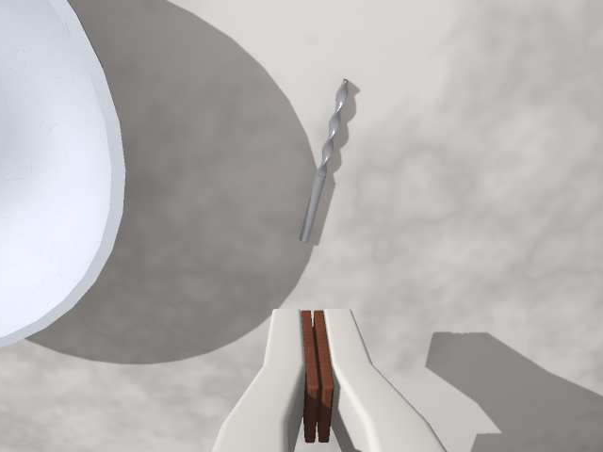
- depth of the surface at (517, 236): 16 cm
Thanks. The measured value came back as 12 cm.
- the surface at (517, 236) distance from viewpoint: 12 cm
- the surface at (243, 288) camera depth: 12 cm
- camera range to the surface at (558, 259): 12 cm
